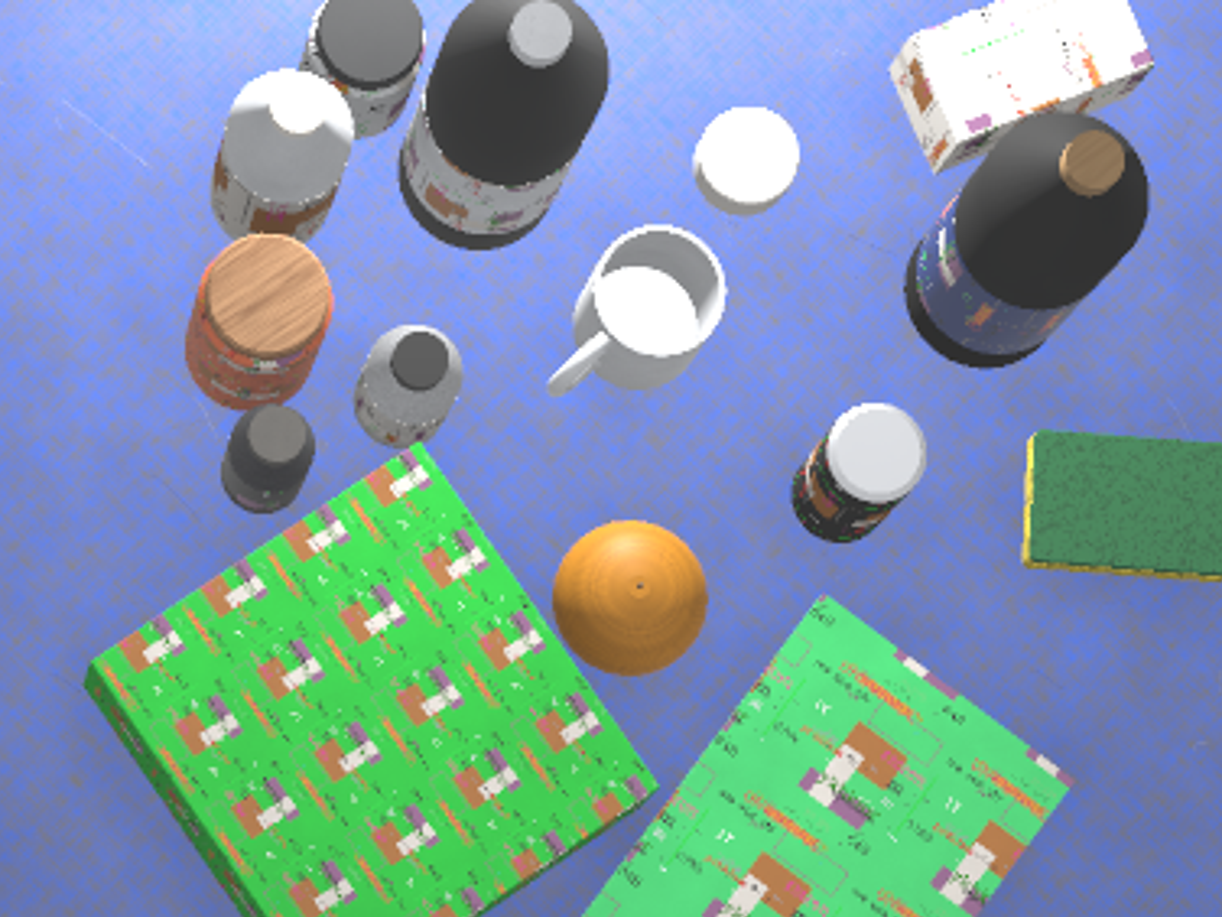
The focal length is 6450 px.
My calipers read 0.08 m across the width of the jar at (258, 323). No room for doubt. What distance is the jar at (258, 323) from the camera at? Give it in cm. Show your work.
Physical size ≈ 8.0 cm (given)
Opposite edges: (197, 299), (319, 345)
Size in pixels = √((319 - 197)² + (345 - 299)²) = 130 px
Distance = focal length · physical size / size in pixels = 6450 · 8.0 / 130 = 396.9 cm
